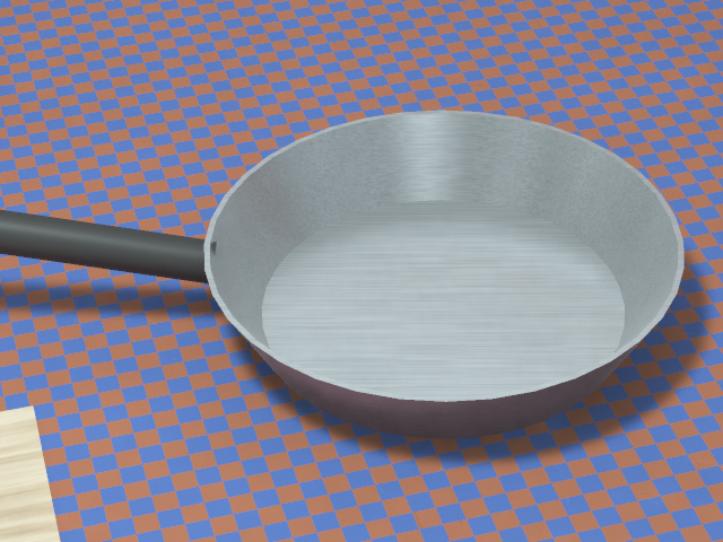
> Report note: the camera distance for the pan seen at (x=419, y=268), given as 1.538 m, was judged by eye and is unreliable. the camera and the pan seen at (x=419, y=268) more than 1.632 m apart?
No
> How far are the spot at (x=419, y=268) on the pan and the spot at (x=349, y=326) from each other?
About 0.06 m
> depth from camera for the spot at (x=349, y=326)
About 1.063 m
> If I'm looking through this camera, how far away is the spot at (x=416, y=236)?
About 1.122 m
